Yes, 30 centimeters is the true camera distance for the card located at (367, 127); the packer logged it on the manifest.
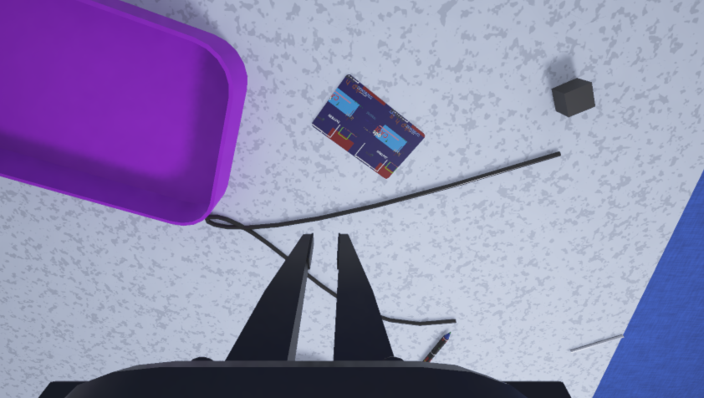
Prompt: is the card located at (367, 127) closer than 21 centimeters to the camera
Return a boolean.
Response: false

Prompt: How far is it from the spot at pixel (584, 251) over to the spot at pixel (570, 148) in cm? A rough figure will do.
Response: 12 centimeters

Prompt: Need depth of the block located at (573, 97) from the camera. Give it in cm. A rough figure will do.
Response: 27 centimeters

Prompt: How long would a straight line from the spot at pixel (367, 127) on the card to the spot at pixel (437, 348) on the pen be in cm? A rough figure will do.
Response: 29 centimeters

